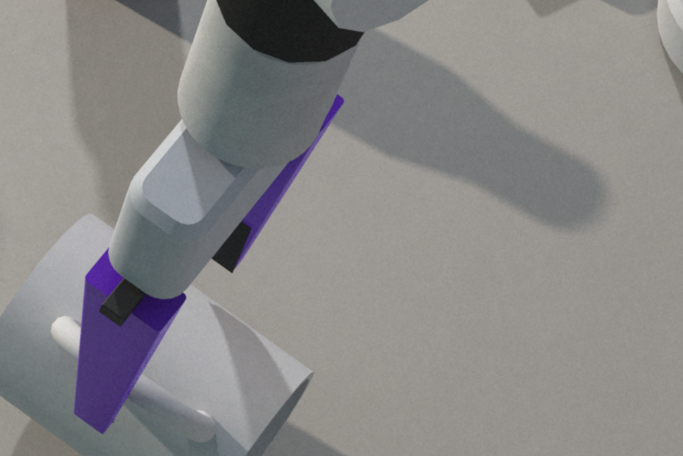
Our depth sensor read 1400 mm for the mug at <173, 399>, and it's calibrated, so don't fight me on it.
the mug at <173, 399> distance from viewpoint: 1400 mm
